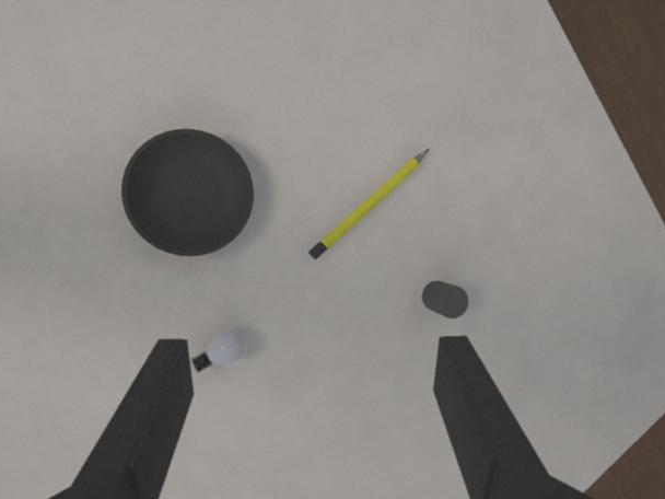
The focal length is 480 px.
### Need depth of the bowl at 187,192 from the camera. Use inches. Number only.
13.1

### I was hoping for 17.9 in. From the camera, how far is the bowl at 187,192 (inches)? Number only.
13.1

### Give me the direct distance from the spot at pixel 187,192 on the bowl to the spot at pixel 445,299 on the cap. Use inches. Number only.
8

